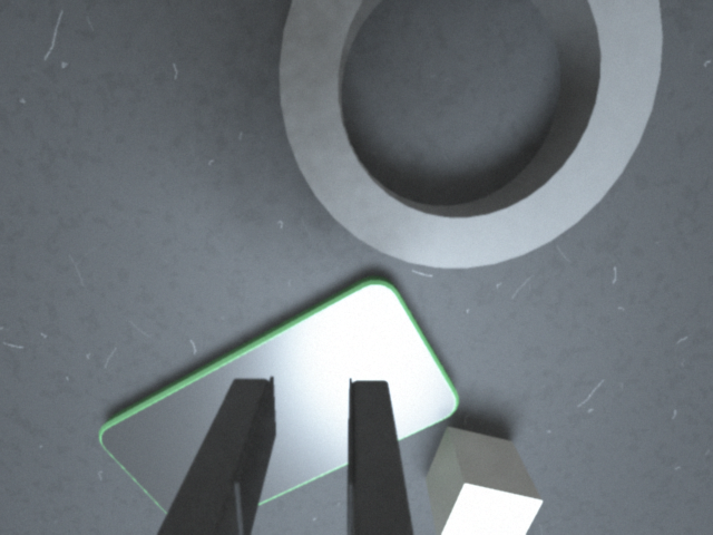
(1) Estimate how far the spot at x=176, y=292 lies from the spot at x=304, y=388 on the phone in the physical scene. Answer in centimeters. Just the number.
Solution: 6.5
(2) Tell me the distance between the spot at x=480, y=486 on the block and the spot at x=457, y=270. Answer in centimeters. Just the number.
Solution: 8.3
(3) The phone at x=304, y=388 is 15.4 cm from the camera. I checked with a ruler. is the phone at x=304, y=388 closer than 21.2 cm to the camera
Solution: Yes.
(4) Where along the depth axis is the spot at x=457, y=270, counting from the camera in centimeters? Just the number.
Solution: 14.7
